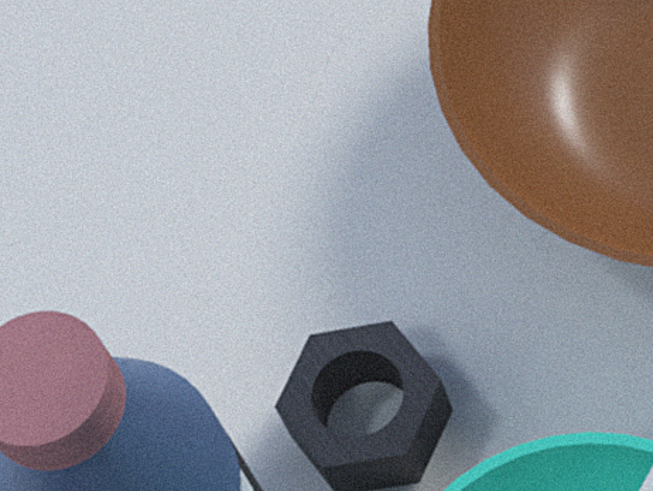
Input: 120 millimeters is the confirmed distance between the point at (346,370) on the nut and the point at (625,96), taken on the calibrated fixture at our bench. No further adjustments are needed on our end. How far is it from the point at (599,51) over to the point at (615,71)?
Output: 9 millimeters
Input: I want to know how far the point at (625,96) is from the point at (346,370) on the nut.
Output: 120 millimeters
